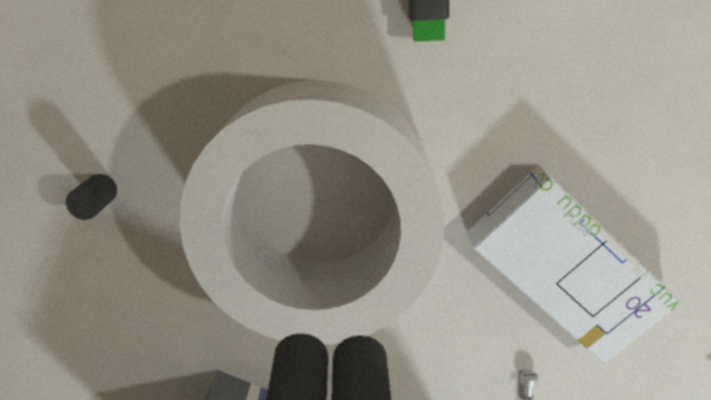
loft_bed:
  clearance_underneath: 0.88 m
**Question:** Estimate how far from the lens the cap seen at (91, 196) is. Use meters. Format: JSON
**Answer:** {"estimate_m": 0.281}

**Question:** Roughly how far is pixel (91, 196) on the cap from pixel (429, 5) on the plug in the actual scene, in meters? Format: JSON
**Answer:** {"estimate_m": 0.175}

